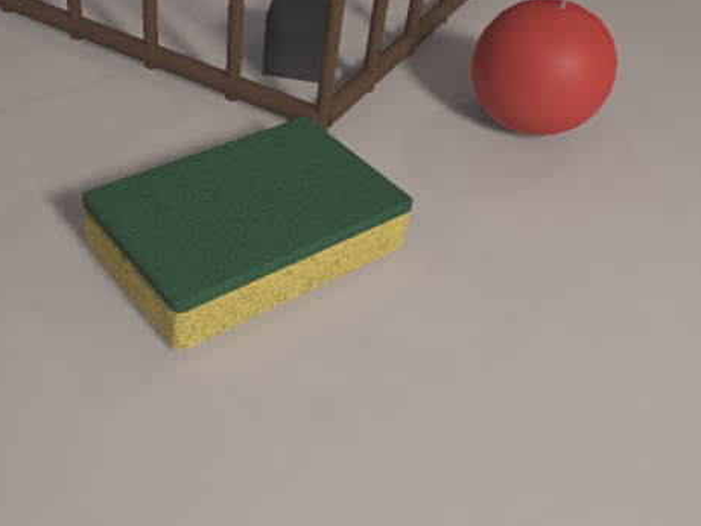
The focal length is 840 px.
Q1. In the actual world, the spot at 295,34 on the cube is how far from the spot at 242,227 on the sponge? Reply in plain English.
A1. ~0.152 meters

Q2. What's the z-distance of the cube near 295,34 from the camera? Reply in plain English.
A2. Around 0.412 meters.

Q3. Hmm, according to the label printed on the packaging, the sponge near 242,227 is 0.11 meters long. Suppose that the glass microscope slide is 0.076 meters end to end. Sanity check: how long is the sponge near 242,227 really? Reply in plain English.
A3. The stated value is 0.11 meters.

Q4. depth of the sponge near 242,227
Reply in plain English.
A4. That's 0.302 meters.

